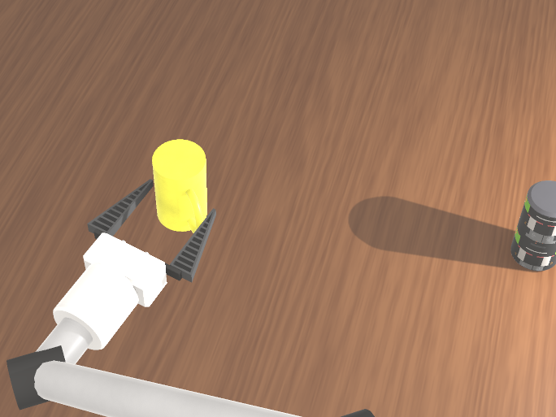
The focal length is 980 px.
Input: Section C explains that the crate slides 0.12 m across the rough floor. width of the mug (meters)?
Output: Maybe 0.06 m.
